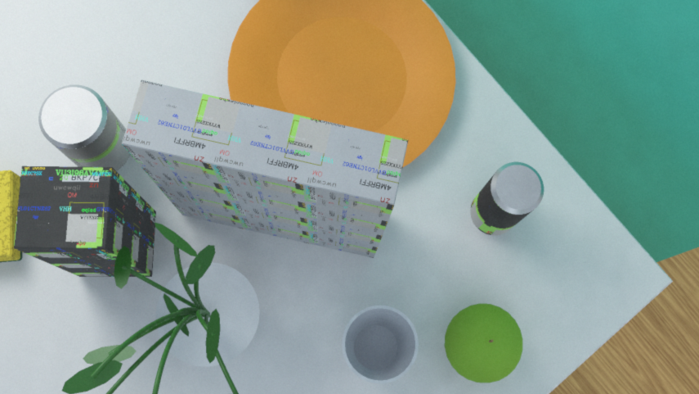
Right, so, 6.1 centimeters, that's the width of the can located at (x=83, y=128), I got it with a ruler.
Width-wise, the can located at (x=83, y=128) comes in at 6.1 centimeters.
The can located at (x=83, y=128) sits 84.5 centimeters from the camera.
